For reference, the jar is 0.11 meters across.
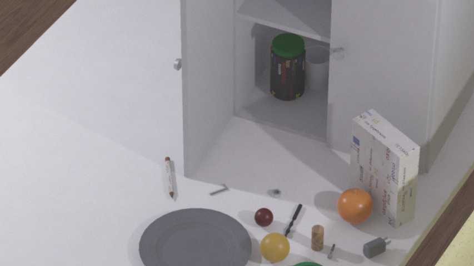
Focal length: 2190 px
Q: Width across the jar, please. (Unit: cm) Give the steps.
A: Real size ≈ 11.0 cm (given)
No estimate is needed, so the answer is 11.0 cm.
